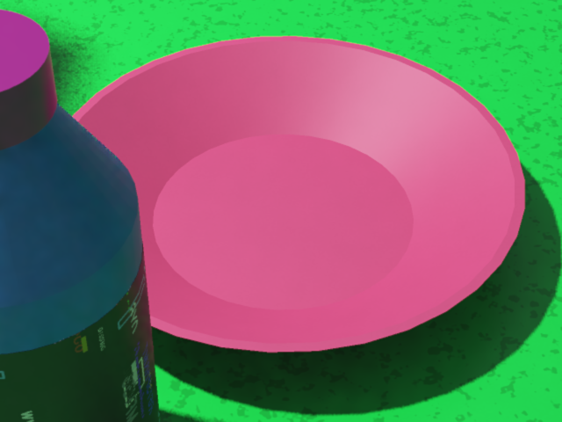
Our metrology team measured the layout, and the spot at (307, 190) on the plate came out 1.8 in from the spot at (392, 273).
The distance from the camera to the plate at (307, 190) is 16.3 in.
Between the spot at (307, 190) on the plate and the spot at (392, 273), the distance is 1.8 in.
